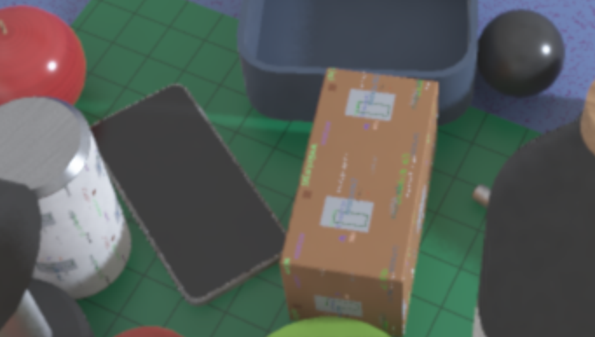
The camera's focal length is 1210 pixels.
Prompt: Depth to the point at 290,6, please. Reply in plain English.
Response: Somewhere near 82.7 cm.

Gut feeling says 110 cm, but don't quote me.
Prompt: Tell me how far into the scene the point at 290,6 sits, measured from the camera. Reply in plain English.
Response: The depth is 82.7 cm.

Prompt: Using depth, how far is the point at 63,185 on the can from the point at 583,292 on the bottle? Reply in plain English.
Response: 29.5 cm or so.

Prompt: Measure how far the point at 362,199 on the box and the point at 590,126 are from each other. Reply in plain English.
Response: Just about 27.1 cm.

